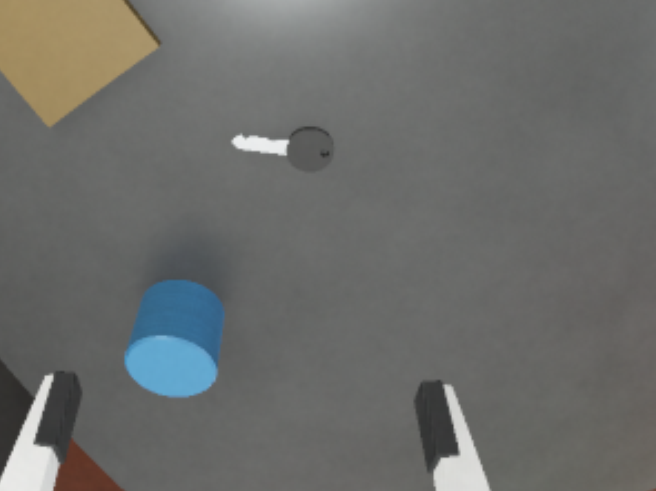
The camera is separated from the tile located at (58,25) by 19.7cm.
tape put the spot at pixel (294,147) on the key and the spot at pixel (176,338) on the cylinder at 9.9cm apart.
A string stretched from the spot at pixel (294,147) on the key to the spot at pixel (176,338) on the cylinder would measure 9.9cm.
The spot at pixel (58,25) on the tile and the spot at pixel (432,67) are 15cm apart.
